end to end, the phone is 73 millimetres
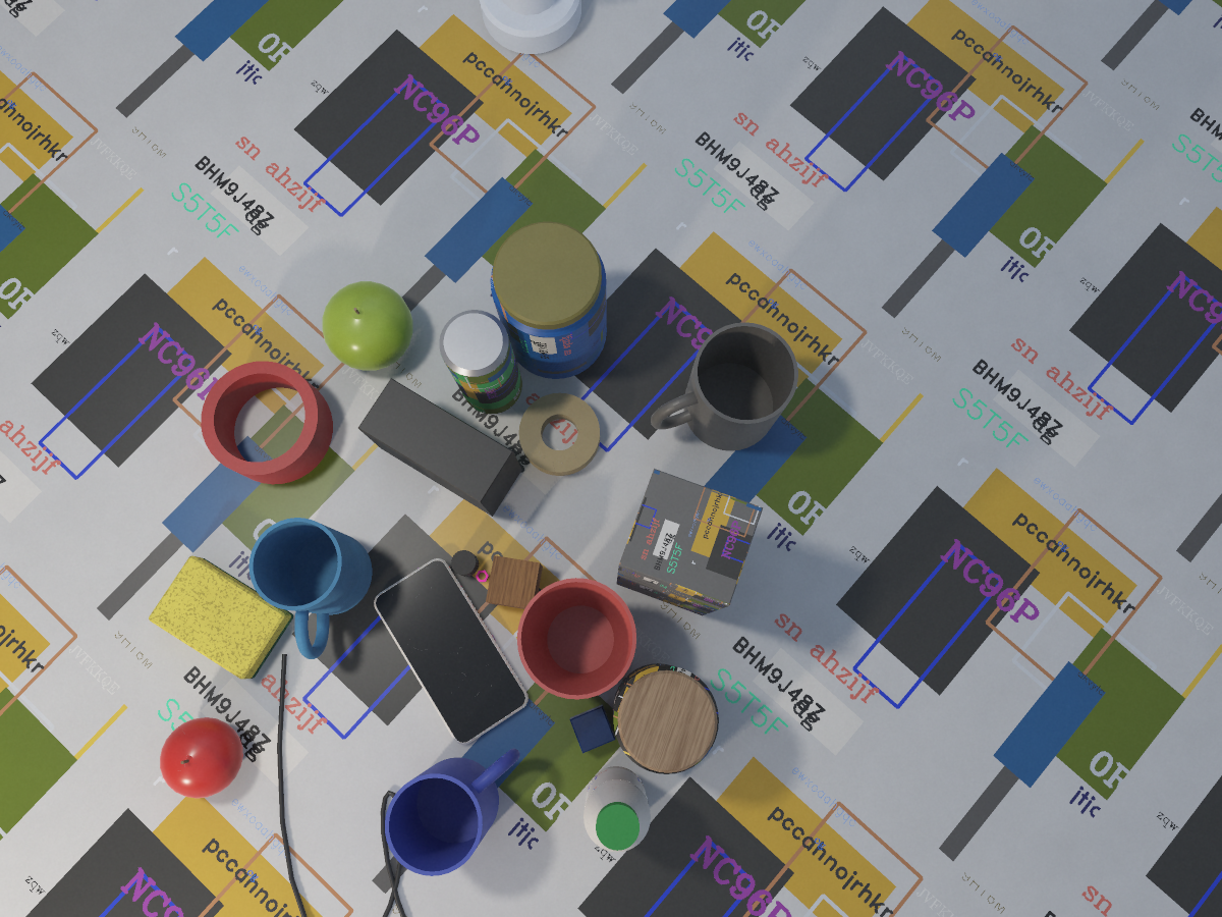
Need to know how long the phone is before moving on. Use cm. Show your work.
True size = 7.3 cm (as stated)
There's nothing to calculate: the length is 7.3 cm.
